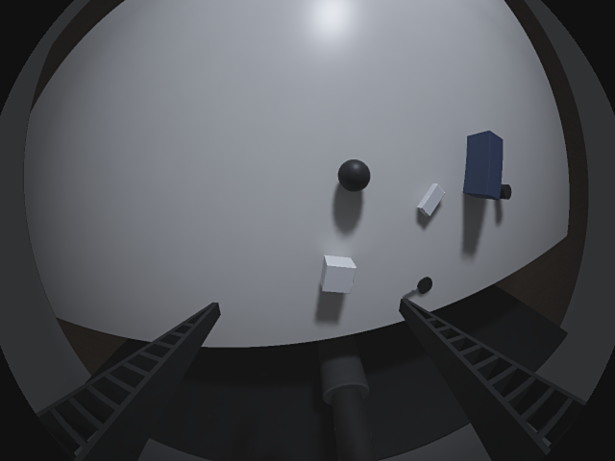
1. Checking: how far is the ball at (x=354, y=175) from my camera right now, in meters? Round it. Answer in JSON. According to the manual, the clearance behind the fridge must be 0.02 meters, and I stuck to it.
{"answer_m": 0.2}
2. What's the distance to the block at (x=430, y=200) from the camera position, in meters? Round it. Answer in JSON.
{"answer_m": 0.23}
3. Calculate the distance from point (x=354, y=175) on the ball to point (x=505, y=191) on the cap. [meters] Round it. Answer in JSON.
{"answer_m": 0.27}
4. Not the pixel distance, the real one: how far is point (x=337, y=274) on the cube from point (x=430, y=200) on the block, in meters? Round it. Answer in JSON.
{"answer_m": 0.15}
